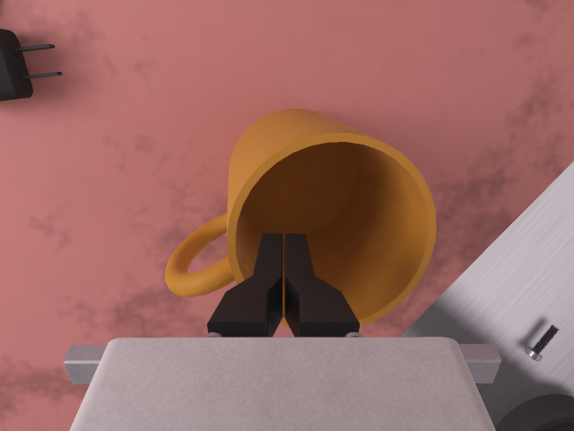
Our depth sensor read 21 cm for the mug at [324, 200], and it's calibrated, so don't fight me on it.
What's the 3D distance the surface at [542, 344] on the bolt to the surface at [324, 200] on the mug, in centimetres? About 16 cm.
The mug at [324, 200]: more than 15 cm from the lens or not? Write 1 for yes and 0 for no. 1
